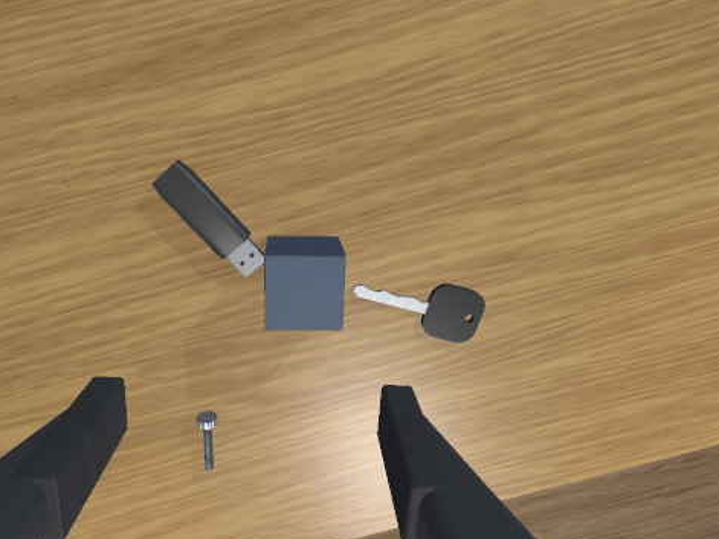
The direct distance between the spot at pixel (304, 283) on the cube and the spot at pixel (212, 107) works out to 7.7 cm.
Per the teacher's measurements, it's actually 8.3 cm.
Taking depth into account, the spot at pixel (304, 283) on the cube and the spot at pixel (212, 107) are 8.3 cm apart.
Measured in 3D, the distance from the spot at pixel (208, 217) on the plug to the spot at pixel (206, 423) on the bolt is 10.1 cm.
